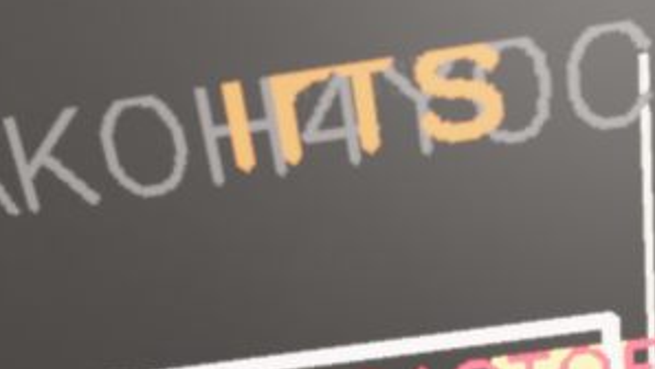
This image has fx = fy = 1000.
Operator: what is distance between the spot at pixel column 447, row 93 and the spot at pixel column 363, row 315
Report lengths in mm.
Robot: 31
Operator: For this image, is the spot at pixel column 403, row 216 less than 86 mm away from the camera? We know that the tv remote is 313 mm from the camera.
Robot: no
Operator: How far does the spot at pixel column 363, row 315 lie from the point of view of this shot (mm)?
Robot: 131
